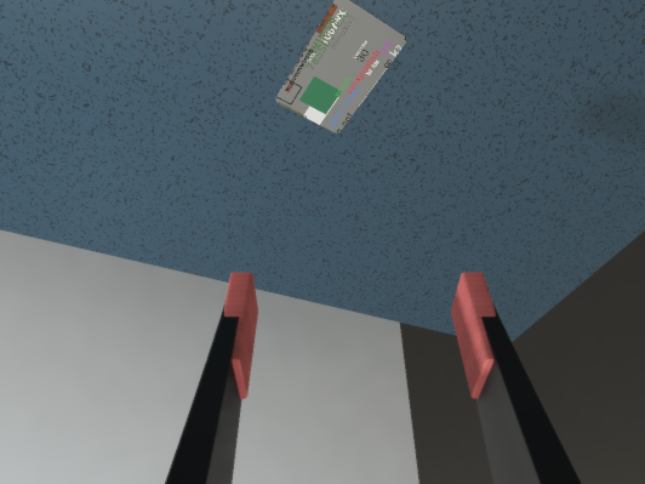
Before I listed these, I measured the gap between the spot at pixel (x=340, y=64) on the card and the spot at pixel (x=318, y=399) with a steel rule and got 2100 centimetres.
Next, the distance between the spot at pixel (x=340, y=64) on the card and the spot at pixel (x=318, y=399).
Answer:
Roughly 54.3 centimetres. The 2100 centimetres figure must have the wrong number or unit.
